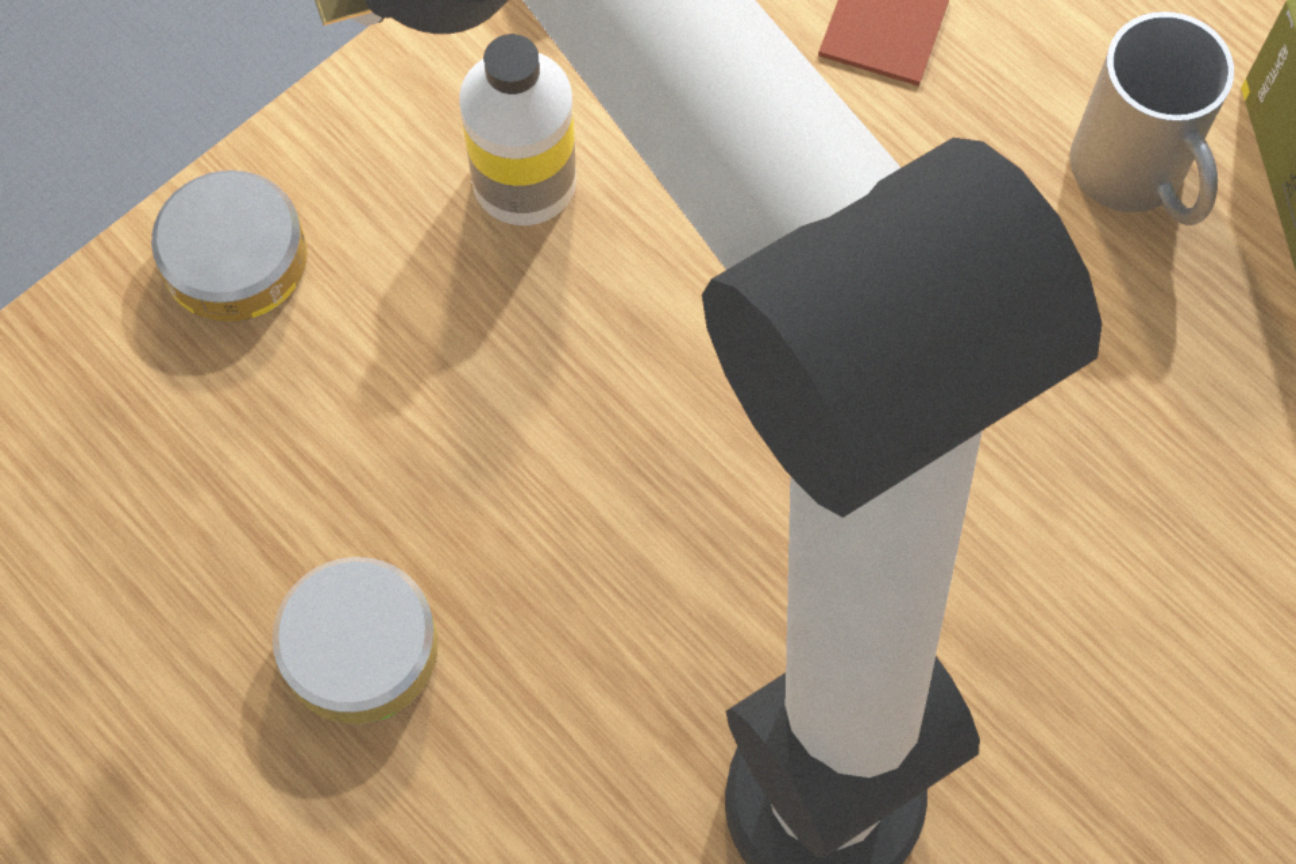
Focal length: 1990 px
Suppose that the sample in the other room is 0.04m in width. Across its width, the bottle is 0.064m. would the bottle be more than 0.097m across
No
